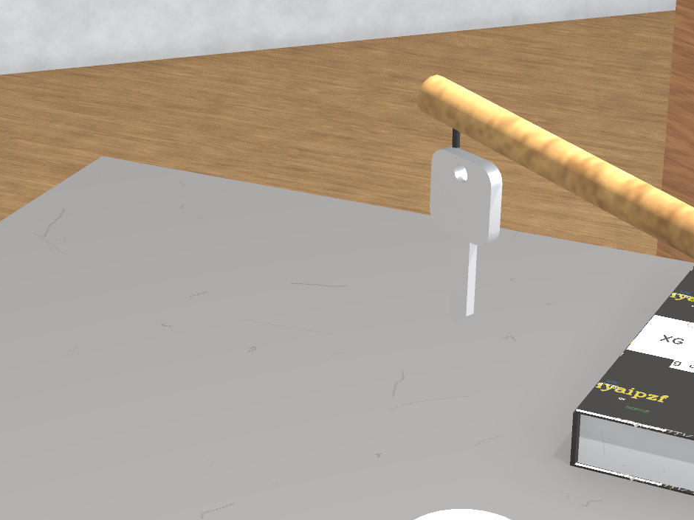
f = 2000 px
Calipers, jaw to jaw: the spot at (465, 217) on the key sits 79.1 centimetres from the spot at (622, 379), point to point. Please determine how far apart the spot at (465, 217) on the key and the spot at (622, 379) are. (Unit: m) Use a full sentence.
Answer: The Euclidean distance from the spot at (465, 217) on the key to the spot at (622, 379) measures 0.791 metres.
